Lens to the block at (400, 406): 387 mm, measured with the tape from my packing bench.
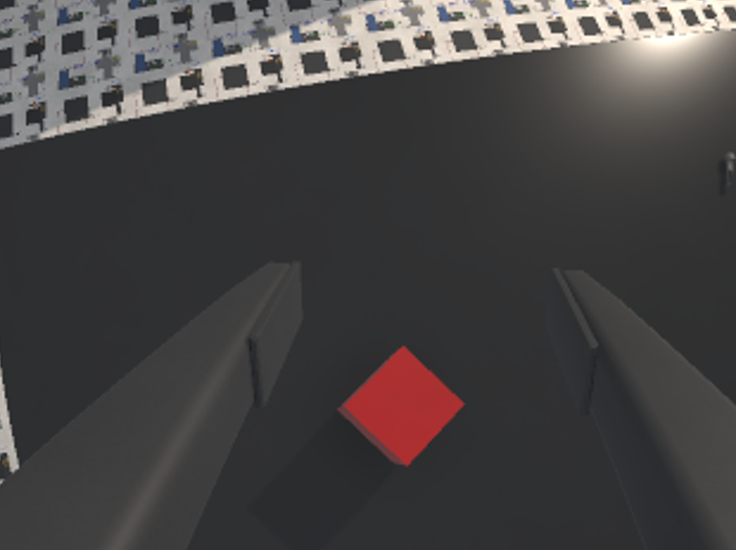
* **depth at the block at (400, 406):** 387 mm
